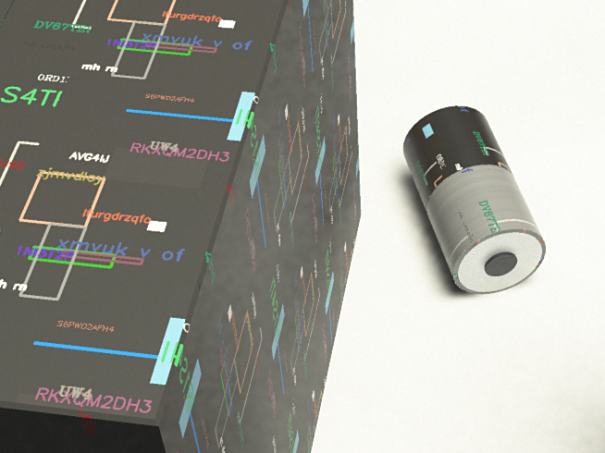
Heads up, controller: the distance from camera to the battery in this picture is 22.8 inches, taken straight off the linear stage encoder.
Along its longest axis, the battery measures 3.7 inches.
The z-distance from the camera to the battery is 22.8 inches.
